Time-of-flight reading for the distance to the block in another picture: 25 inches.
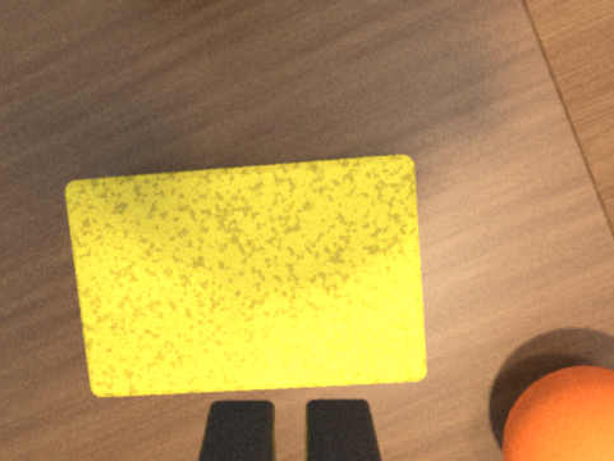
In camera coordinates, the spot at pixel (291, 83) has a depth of 8.4 inches.
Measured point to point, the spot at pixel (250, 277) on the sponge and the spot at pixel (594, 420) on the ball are 4.3 inches apart.
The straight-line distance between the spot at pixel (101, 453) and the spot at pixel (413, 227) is 6.1 inches.
